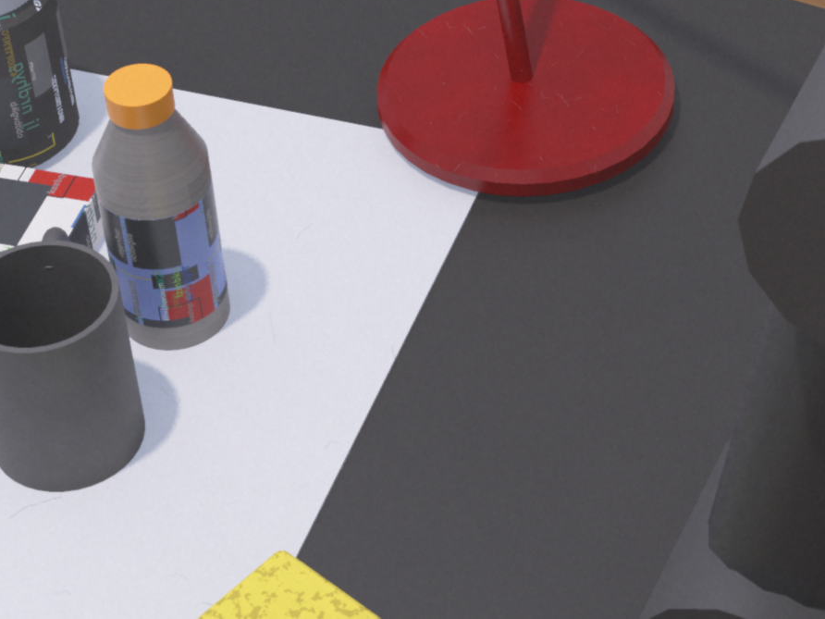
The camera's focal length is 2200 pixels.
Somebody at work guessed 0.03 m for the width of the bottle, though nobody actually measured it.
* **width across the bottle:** 0.052 m
